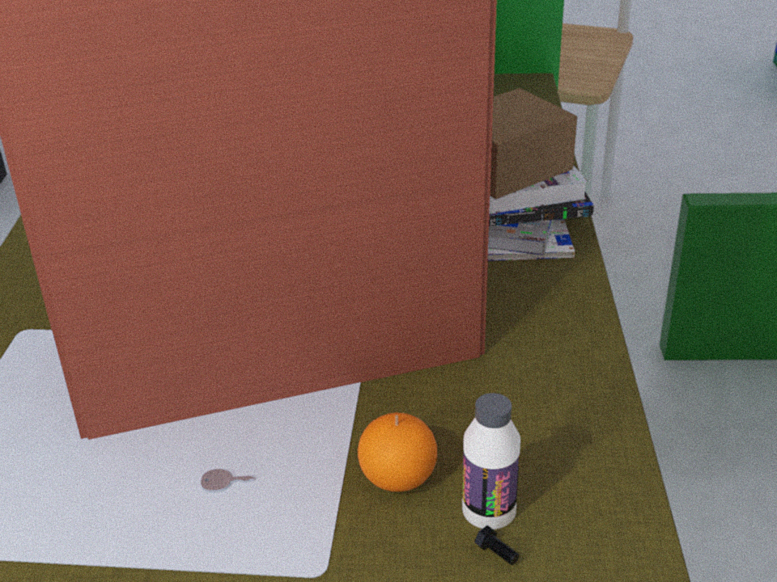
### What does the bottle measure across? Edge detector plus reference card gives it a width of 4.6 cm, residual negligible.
4.6 cm.

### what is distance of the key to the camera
95.8 cm.

